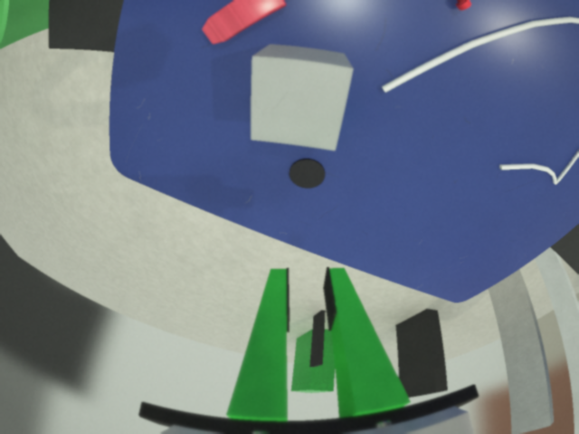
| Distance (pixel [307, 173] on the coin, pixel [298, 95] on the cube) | 7 cm |
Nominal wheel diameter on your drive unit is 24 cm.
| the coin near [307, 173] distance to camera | 15 cm |
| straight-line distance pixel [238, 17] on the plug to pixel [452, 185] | 16 cm |
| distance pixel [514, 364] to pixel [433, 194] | 151 cm |
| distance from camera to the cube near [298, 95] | 8 cm |
